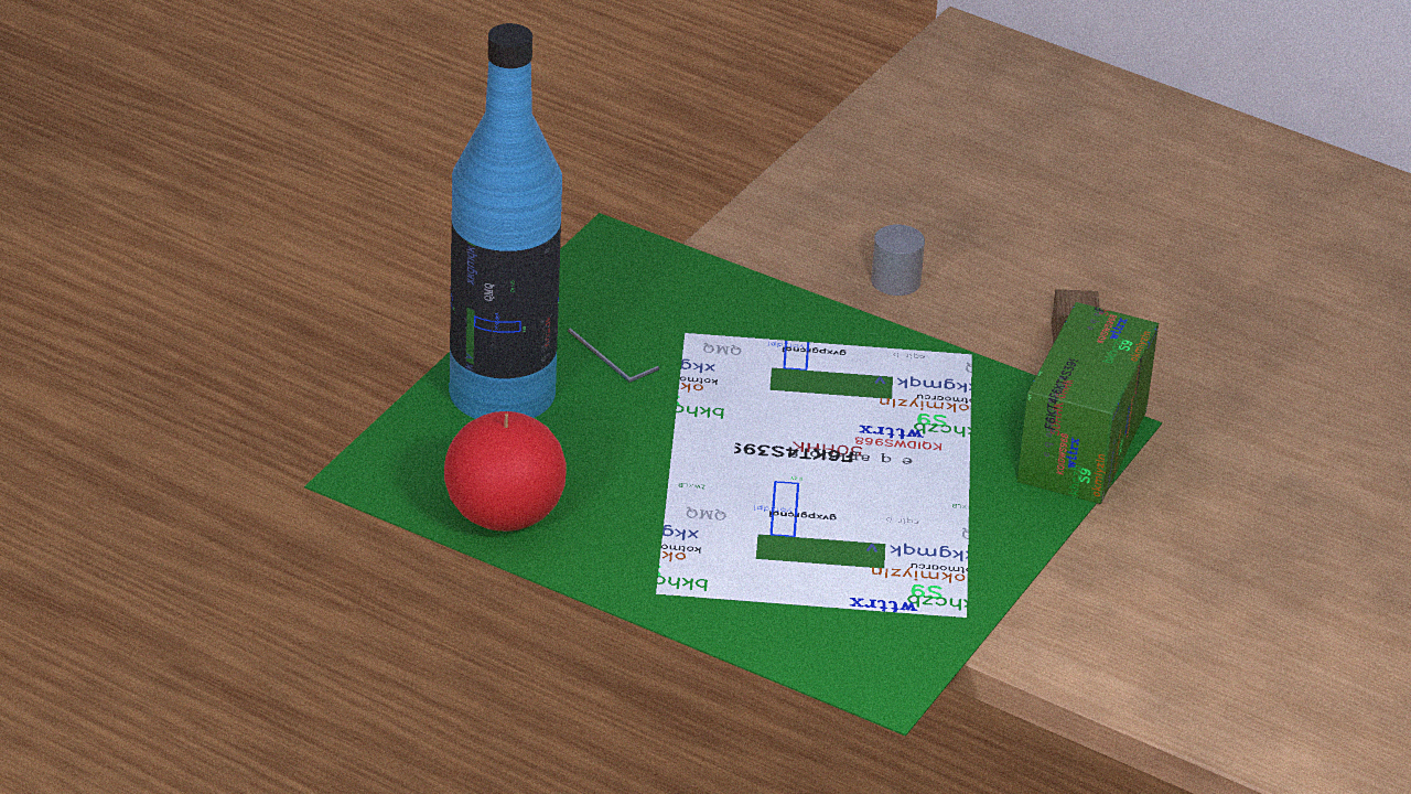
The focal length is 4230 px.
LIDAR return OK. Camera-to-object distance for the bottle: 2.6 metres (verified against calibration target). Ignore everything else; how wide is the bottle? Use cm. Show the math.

Depth = 260.0 cm (your figure)
Edges: (452, 220), (560, 222)
Size in the image = sqrt((560 - 452)^2 + (222 - 220)^2) = 108 px
Actual size = depth * size in the image / focal length = 260.0 * 108 / 4230 = 6.6 cm
